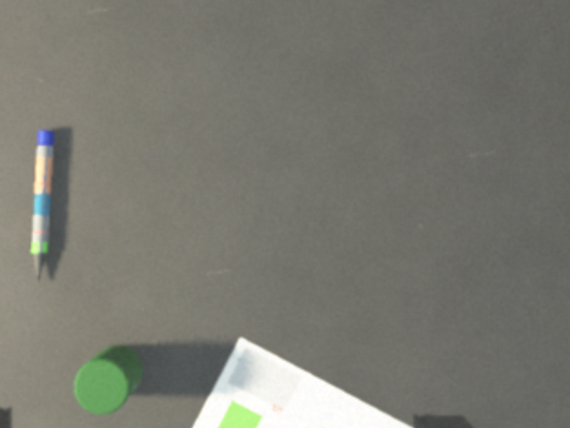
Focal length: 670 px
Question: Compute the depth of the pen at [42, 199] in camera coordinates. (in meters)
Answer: The distance from the camera to the pen at [42, 199] is 0.44 metres.

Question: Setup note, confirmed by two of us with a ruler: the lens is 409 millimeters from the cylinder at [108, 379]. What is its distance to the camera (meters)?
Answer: The cylinder at [108, 379] has a depth from the camera of 0.409 metres.

